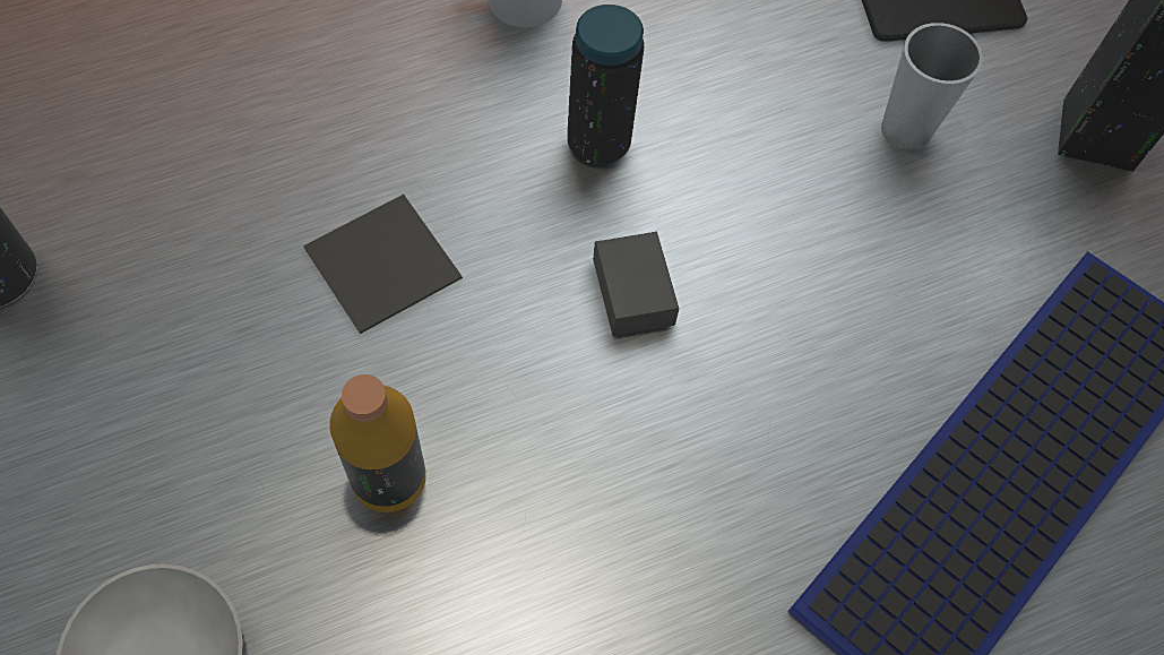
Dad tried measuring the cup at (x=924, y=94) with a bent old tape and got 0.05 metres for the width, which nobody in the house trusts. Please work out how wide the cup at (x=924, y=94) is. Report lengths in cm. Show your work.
Depth ≈ 98.9 cm
Edges: (898, 66), (954, 106)
Span in the image = √((954 − 898)² + (106 − 66)²) = 69 px
Focal length ≈ 1140 px
True span = depth × span in the image / focal length = 98.9 × 69 / 1140 = 6.0 cm
